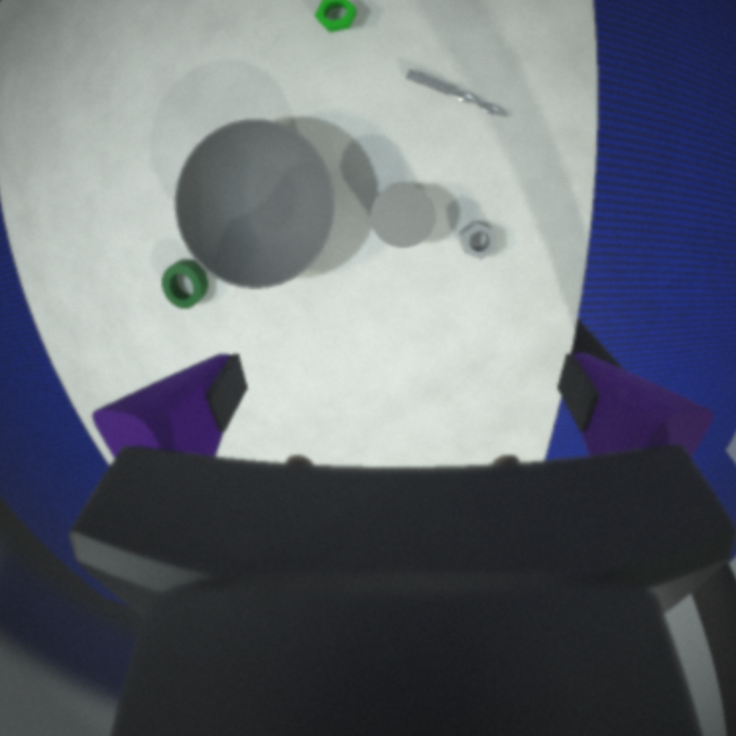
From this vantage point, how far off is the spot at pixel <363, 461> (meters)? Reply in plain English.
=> About 0.522 m.
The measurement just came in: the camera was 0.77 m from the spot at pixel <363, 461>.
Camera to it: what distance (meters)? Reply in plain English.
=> No need to estimate: it's 0.77 m.
